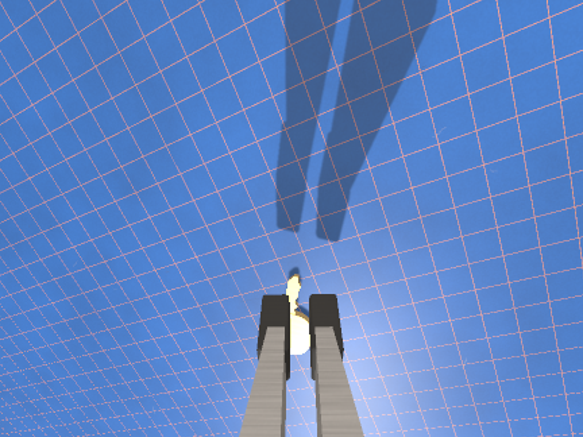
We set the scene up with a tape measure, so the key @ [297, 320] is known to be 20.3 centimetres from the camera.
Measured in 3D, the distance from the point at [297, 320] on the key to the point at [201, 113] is 13.5 centimetres.
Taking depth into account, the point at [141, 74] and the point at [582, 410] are 32.4 centimetres apart.
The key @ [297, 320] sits 20.3 centimetres from the camera.
